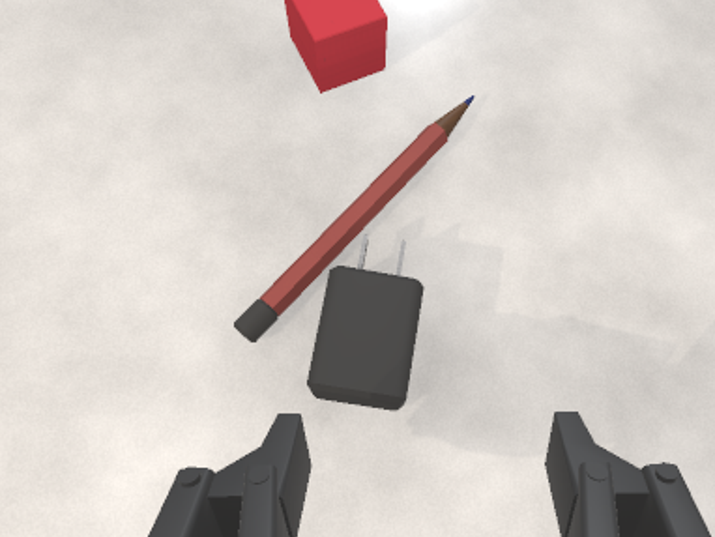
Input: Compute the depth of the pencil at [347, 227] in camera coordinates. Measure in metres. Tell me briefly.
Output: Looks like 0.201 metres.
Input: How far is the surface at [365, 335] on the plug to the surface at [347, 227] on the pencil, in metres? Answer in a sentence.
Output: It comes to 0.045 metres.
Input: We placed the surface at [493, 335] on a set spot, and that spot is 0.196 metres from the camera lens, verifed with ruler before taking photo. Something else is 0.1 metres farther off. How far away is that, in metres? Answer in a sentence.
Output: That comes to 0.296 metres.
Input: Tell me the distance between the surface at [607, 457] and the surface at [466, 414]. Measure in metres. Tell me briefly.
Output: 0.069 metres
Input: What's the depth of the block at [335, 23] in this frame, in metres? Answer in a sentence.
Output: It's 0.208 metres away.
